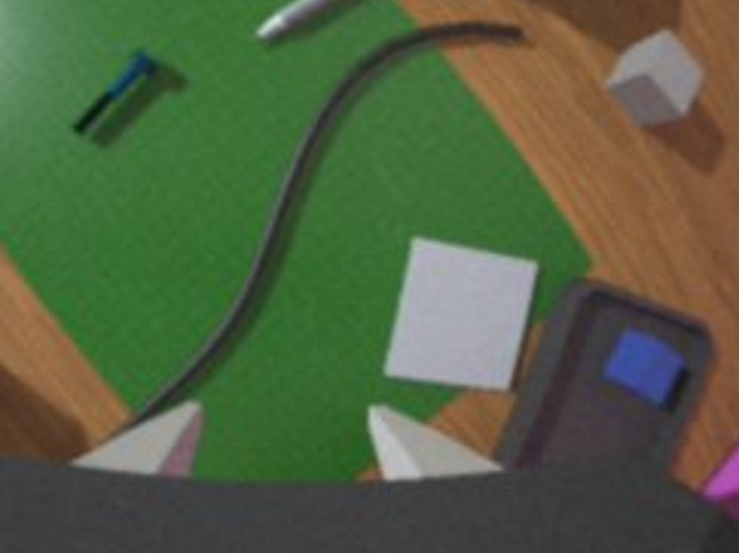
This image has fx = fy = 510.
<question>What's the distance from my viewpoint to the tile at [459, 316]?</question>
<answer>Roughly 26.7 cm.</answer>
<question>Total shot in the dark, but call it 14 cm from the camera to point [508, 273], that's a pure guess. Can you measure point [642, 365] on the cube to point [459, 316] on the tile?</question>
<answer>Roughly 11.3 cm.</answer>
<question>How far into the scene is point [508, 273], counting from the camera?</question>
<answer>I'd estimate 27 cm.</answer>
